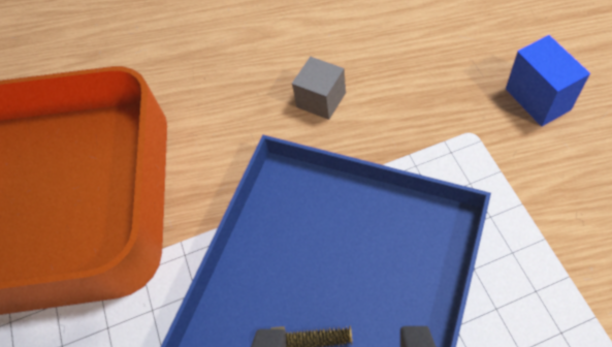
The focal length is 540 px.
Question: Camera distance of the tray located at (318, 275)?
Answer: Around 13.5 inches

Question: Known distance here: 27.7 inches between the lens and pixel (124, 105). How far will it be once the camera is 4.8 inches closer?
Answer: 22.9 inches

